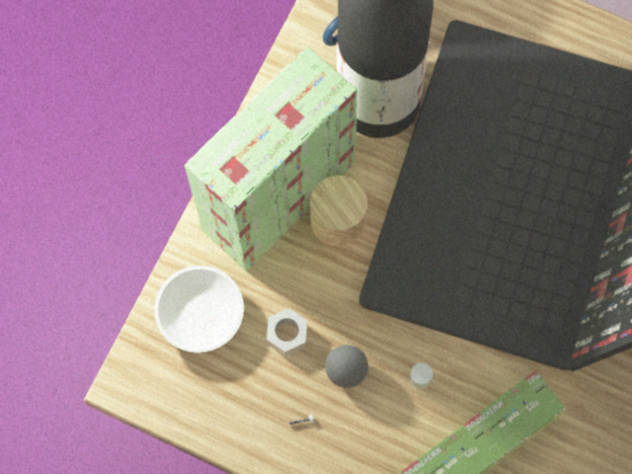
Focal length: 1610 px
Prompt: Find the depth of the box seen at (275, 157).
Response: 147 cm

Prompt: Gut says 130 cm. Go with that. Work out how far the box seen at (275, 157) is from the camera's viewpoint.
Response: 147 cm

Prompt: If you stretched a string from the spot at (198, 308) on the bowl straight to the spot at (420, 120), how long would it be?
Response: 30 cm

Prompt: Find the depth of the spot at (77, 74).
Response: 237 cm

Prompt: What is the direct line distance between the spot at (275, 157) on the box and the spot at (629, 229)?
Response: 36 cm

